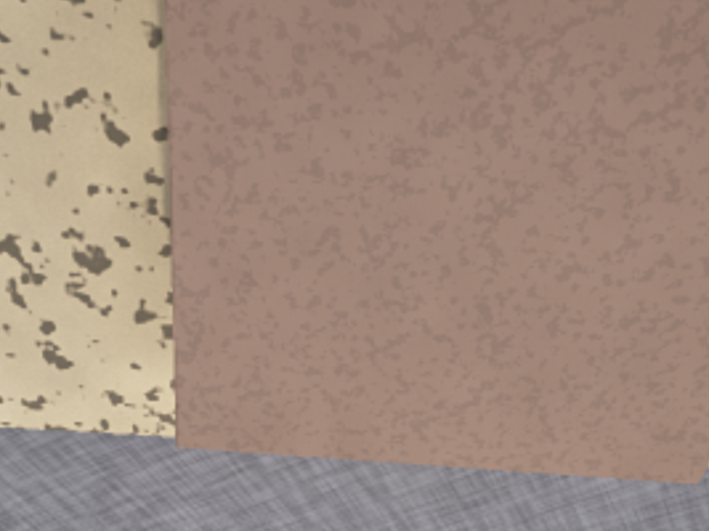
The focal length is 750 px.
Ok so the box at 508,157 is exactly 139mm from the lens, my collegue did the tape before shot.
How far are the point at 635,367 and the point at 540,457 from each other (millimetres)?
Straight line: 33mm.

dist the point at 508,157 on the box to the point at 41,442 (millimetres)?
I get 163mm.

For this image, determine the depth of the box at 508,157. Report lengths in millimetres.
Using the given value, 139mm.

